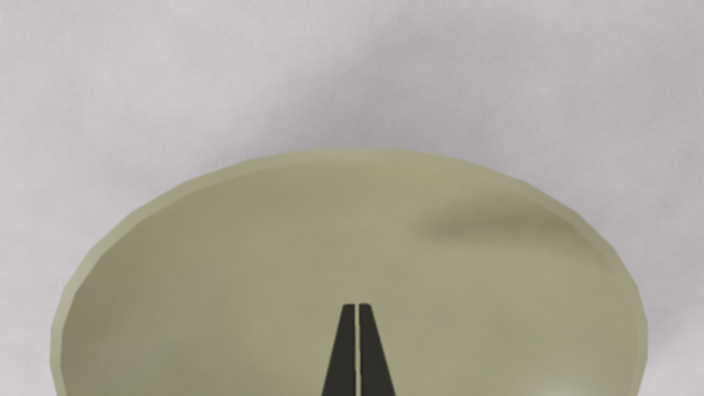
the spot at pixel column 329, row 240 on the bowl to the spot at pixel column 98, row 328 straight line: 0.08 meters.
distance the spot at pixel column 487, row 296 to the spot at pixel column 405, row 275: 0.03 meters.
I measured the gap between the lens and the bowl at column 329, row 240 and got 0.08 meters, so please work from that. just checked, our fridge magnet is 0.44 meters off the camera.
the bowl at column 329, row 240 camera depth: 0.08 meters.
